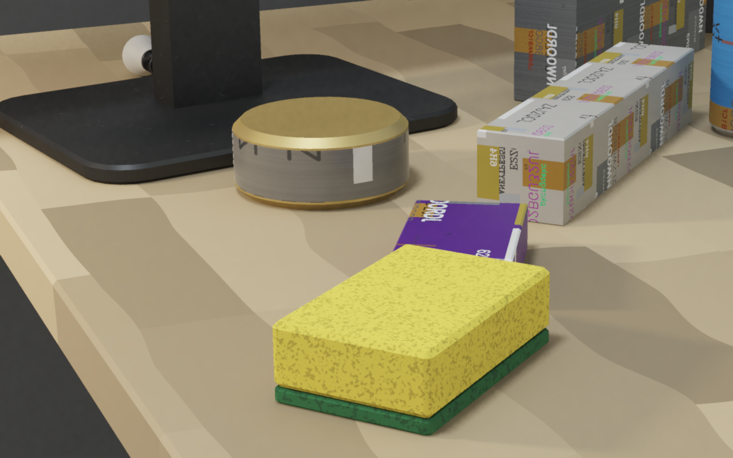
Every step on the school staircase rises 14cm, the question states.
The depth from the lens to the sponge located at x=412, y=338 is 61.8cm.
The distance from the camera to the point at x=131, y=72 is 111.1cm.
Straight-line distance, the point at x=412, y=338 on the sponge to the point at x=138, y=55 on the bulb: 52.3cm.
